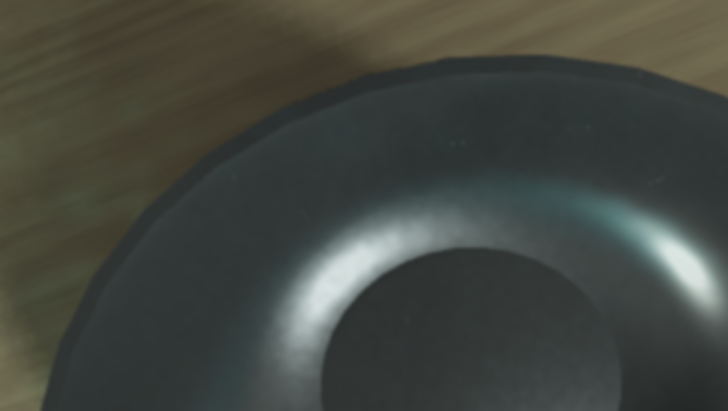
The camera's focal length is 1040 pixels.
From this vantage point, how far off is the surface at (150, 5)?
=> about 9.3 inches
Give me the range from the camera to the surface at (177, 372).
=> about 9.5 inches
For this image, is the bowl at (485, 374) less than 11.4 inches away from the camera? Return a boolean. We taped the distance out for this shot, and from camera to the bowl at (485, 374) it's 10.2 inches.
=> true
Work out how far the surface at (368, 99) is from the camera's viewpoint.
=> about 8 inches
